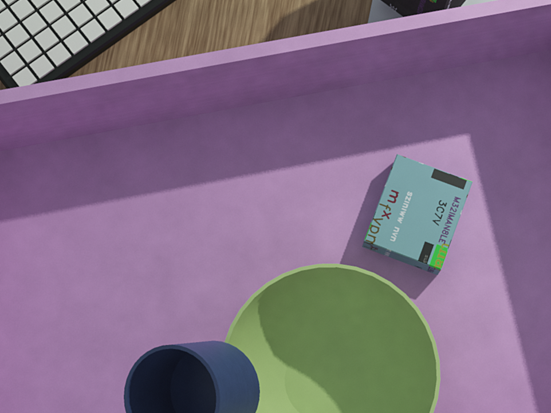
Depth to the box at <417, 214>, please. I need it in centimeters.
114

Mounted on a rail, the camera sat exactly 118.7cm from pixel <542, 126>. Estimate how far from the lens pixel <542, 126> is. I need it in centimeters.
118.7

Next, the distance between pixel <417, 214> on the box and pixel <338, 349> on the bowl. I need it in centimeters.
13.7

